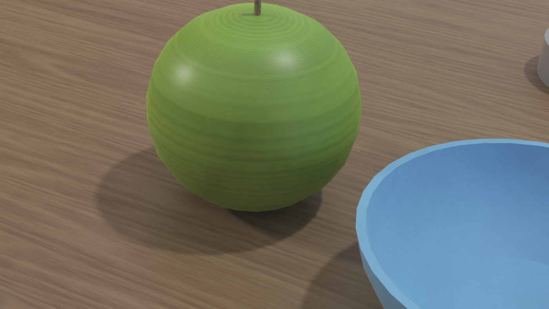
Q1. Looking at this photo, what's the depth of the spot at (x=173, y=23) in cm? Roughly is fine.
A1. 47

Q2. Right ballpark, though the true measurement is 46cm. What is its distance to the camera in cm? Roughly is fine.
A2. 46

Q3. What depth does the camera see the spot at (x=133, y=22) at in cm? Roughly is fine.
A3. 46

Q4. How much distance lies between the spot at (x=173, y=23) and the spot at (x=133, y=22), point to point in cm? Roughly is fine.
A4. 2

